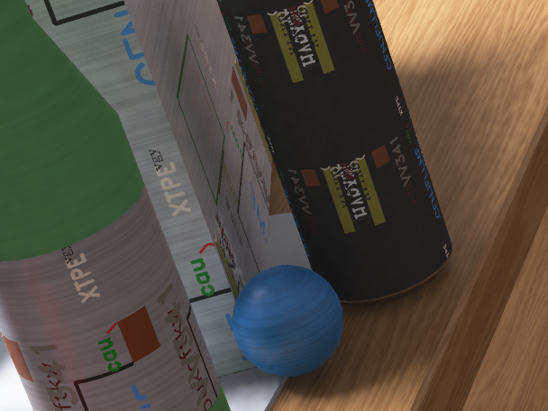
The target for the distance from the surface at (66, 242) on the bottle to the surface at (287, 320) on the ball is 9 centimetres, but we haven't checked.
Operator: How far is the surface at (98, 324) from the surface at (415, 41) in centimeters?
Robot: About 42.4 centimetres.
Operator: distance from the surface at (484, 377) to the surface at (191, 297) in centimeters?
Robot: About 133.4 centimetres.
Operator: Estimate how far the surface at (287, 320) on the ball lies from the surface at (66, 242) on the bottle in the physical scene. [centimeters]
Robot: About 13 centimetres.
